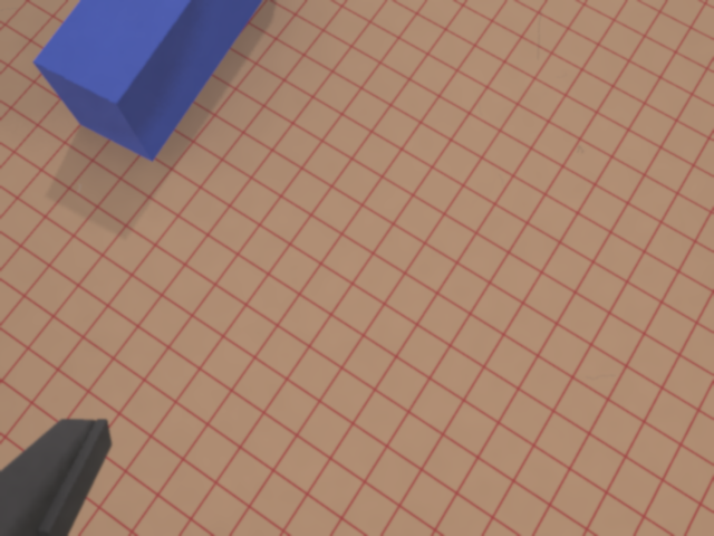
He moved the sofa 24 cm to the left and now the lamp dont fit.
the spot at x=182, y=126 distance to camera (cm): 26.5
